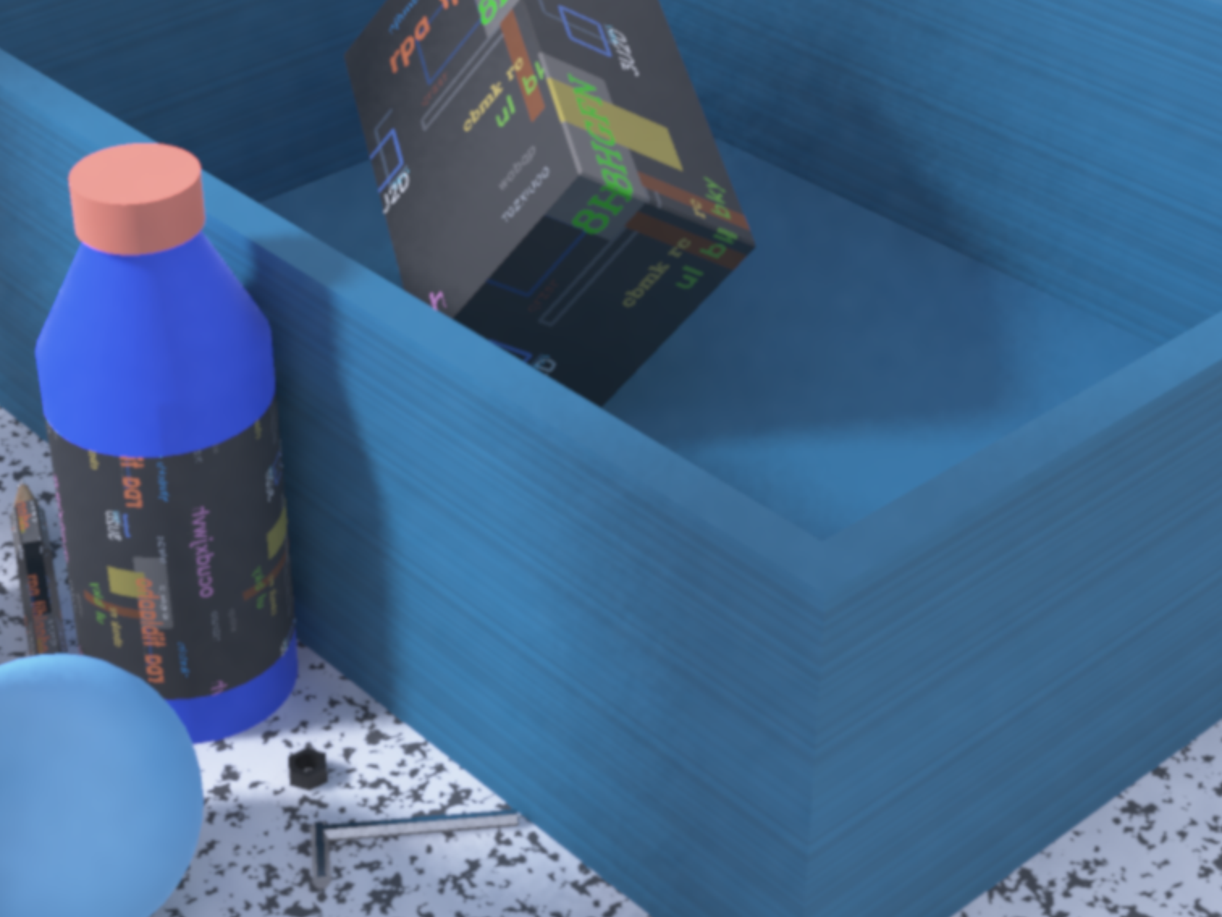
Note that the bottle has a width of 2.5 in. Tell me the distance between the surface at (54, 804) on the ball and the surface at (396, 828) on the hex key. 4.5 in
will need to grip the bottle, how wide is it 2.5 in
